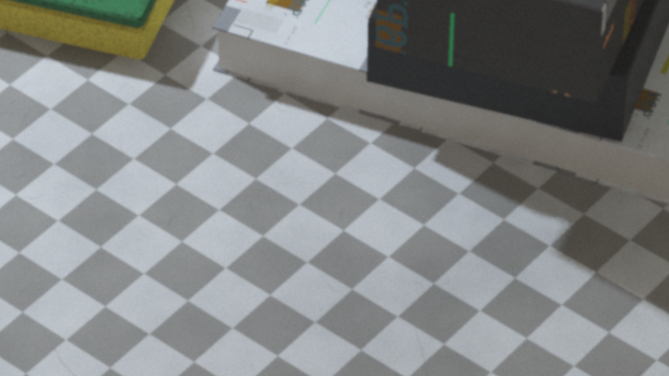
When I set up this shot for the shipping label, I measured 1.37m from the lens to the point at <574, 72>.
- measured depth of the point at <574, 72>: 1.37m
